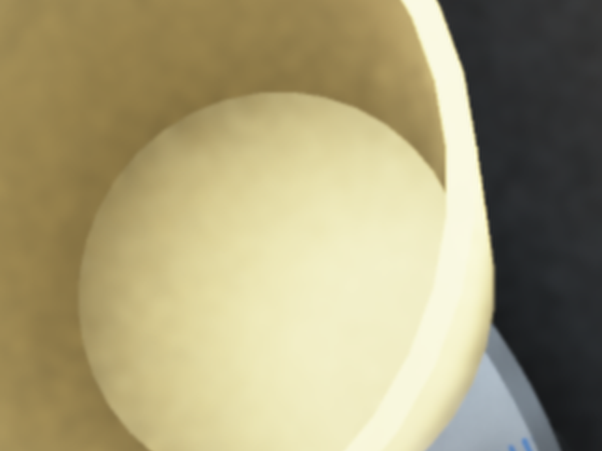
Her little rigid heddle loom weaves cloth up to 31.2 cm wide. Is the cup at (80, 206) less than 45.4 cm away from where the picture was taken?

yes

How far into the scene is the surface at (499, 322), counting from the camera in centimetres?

Measured from the camera, the surface at (499, 322) is 50.2 cm away.

